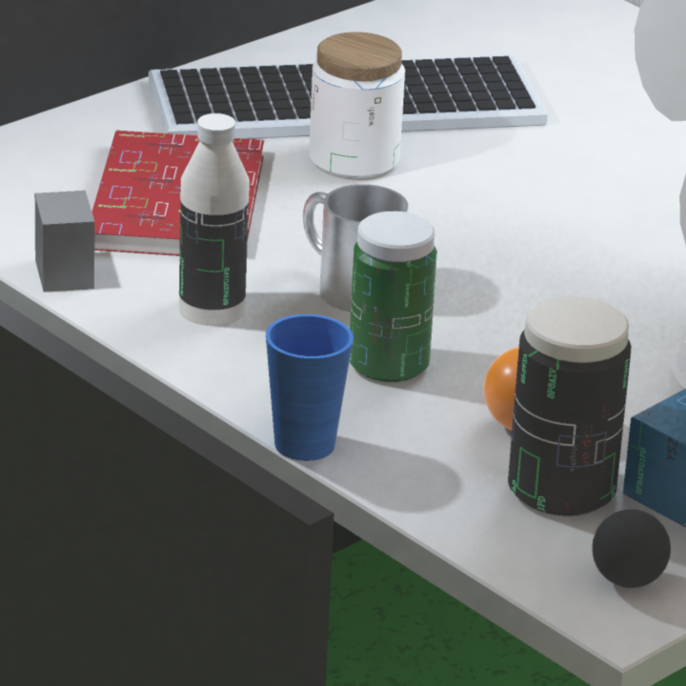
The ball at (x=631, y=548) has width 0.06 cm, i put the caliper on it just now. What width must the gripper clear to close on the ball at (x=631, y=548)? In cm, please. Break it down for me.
0.06 cm can't be right, so I'll go by the picture.
Depth ≈ 219.9 cm
Endpoints: (592, 548), (670, 548)
Size in pixels = 670 - 592 = 78 px
Focal length ≈ 3070 px
Real size = depth · size in pixels / focal length = 219.9 · 78 / 3070 = 5.6 cm
